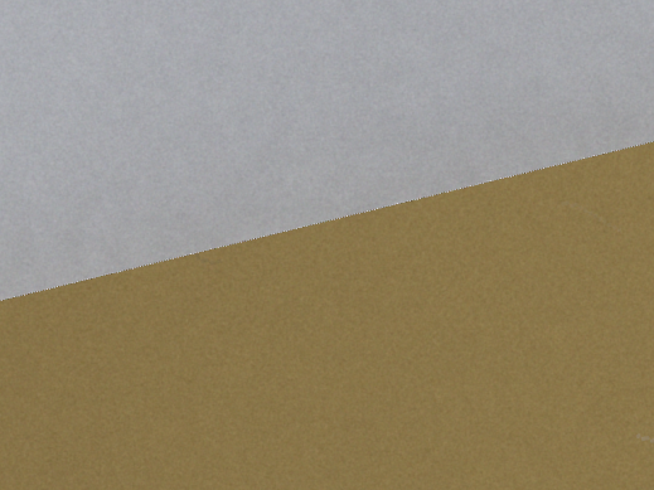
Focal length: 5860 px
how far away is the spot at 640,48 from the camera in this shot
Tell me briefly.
Close to 49 centimetres.
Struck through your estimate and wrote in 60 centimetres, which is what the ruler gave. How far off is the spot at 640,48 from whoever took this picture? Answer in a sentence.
The depth is 60 centimetres.
